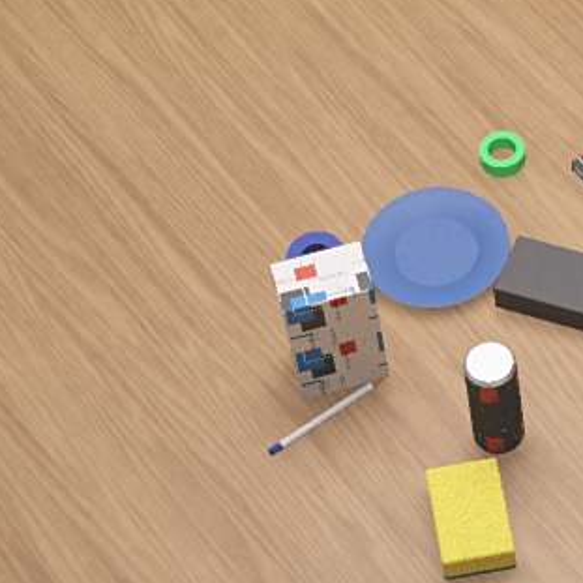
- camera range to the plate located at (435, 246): 3 m
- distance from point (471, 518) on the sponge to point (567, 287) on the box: 0.3 m
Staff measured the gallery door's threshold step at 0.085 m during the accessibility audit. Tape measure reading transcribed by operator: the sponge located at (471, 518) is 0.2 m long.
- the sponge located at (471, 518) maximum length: 0.2 m
